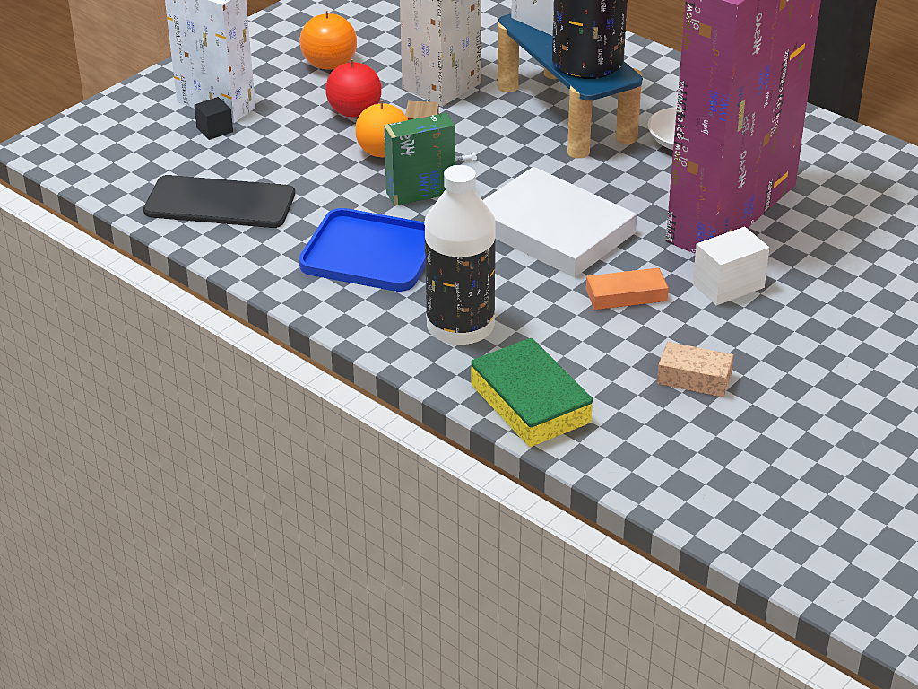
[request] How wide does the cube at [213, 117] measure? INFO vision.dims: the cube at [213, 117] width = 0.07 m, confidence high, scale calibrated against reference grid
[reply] 0.07 m
